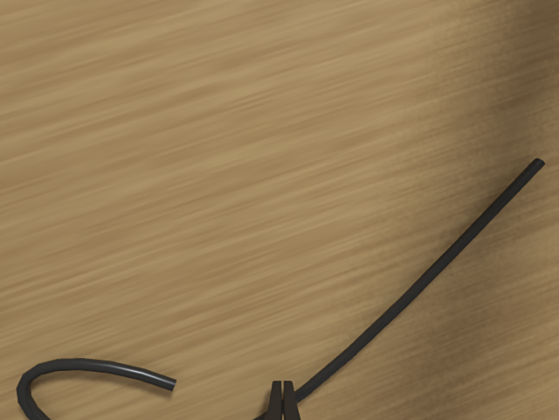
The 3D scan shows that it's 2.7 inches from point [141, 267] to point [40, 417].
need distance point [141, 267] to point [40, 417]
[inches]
2.7 inches.
